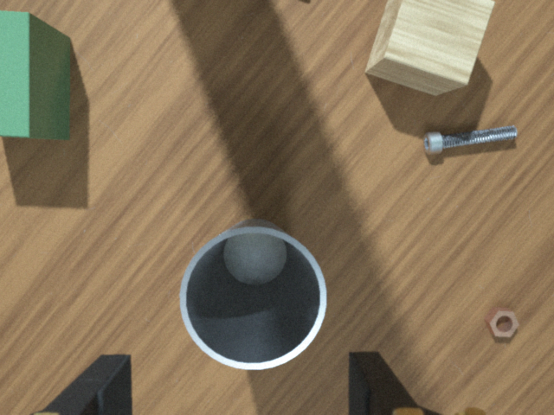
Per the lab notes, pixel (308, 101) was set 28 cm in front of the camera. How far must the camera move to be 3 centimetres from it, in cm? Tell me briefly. It works out to 25 centimetres.
